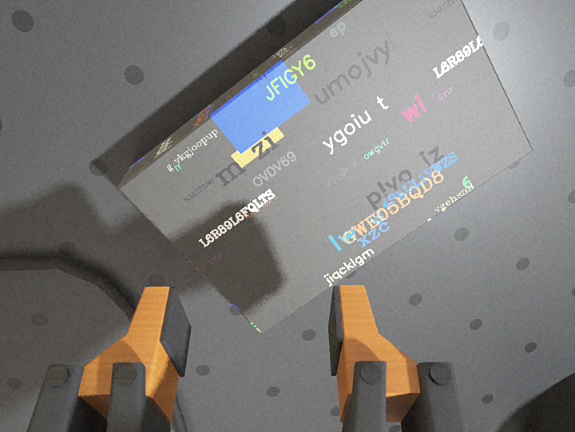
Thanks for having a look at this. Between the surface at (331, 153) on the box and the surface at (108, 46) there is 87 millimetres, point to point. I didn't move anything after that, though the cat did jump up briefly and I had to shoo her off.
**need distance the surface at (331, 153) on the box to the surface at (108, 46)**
It comes to 87 millimetres.

